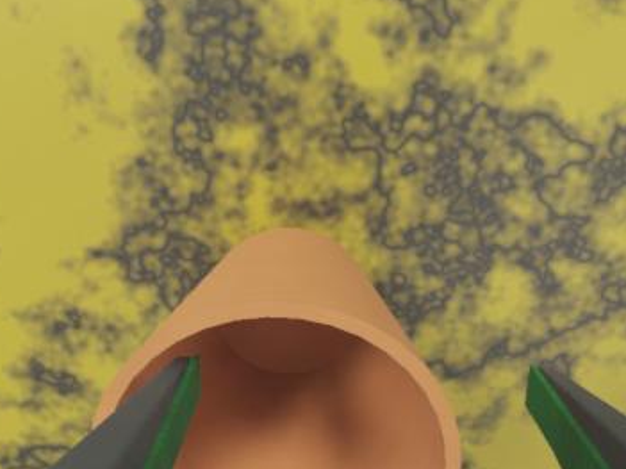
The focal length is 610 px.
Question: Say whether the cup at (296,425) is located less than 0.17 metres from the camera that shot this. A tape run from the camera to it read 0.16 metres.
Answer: Yes

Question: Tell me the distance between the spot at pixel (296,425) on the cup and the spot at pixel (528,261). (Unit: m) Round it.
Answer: 0.08 metres

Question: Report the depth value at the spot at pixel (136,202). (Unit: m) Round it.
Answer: 0.17 metres

